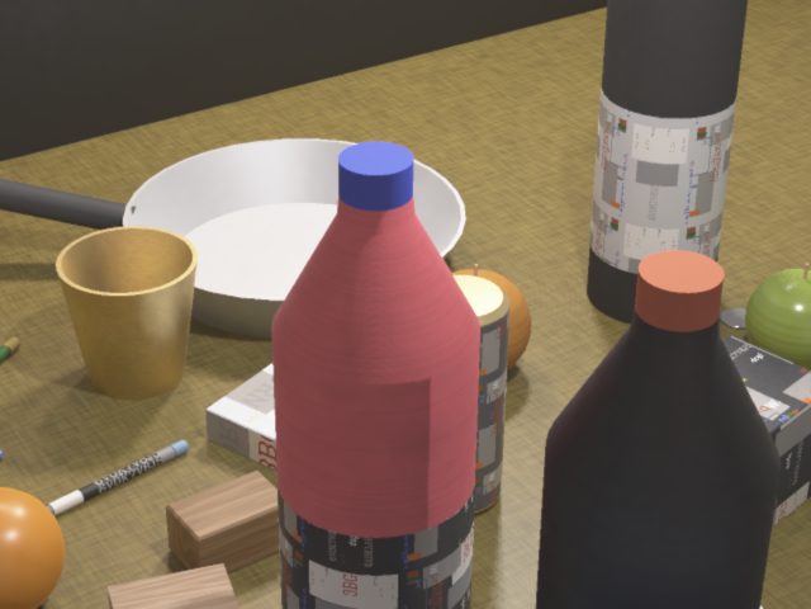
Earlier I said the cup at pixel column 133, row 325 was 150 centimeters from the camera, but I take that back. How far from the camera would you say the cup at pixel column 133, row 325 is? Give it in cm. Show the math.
Actual size ≈ 7.5 cm
Edge pixels: (68, 305), (189, 319)
Size in the image = sqrt((189 - 68)^2 + (319 - 305)^2) = 122 px
Focal length ≈ 1720 px
Distance from the camera = focal length * actual size / size in the image = 1720 * 7.5 / 122 = 105.7 cm
